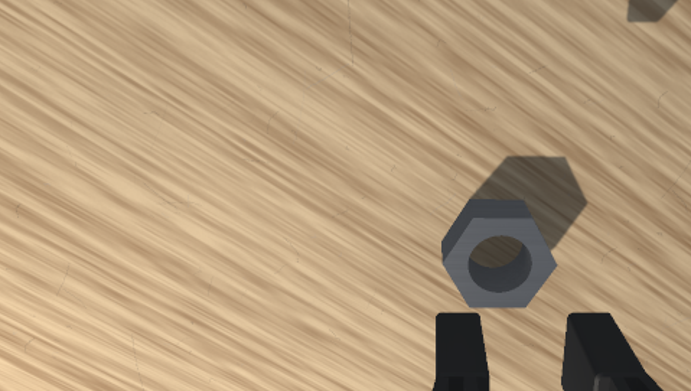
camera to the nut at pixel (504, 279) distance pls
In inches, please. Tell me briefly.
It's 6.3 inches away.

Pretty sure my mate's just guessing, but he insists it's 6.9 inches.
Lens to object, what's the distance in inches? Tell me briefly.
6.3 inches or so.

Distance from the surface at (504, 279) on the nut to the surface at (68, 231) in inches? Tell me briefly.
My estimate is 6 inches.

